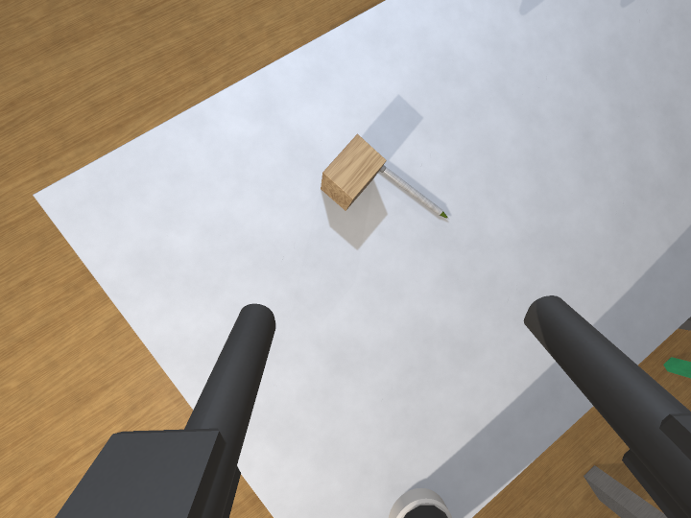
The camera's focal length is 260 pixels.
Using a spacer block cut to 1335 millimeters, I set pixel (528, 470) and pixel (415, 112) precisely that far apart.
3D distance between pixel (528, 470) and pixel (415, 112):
1335 millimeters
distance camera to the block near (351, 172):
232 millimeters
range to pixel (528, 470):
979 millimeters
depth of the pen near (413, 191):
285 millimeters
